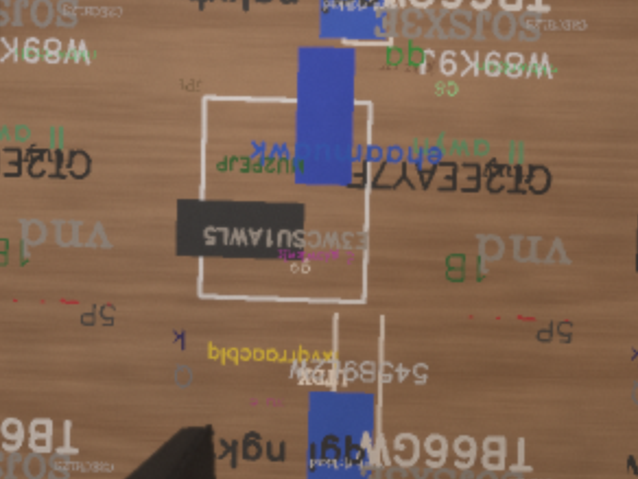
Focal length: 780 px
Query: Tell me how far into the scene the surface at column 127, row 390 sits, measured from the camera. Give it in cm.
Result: around 28.2cm
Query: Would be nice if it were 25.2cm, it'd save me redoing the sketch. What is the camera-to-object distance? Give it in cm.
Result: around 28.2cm
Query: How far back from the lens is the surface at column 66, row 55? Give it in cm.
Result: around 26.8cm
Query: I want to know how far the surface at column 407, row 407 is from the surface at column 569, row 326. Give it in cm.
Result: around 6.2cm
